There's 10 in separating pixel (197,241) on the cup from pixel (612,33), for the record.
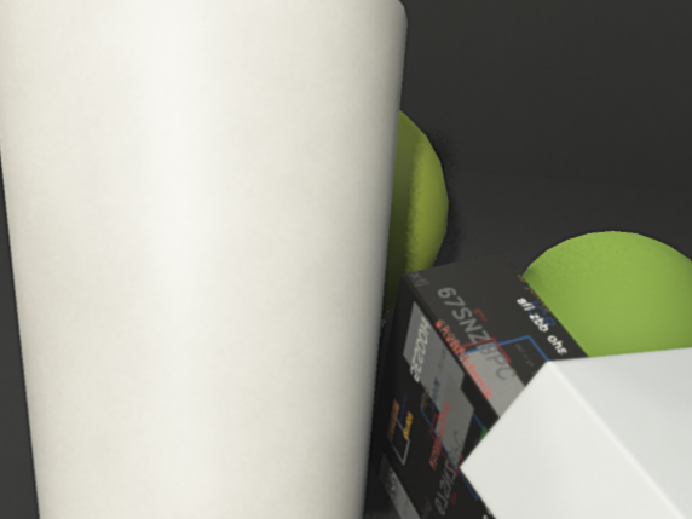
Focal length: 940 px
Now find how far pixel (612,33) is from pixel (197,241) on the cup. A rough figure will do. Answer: 10 in
